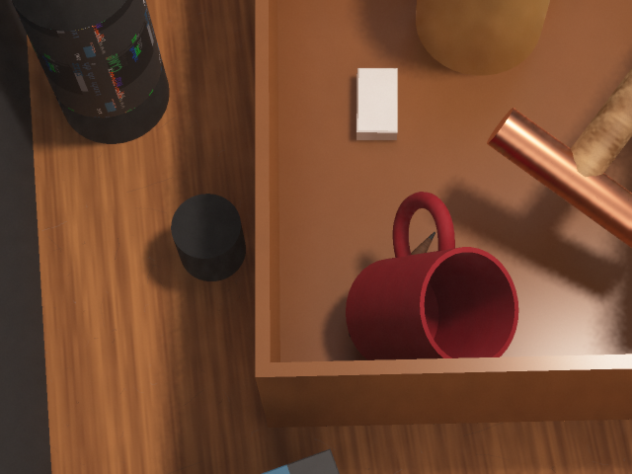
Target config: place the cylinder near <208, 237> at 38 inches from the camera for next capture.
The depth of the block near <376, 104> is 34 inches.
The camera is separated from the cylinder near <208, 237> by 31 inches.
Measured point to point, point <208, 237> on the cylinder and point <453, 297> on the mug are 6 inches apart.
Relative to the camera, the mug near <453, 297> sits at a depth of 31 inches.
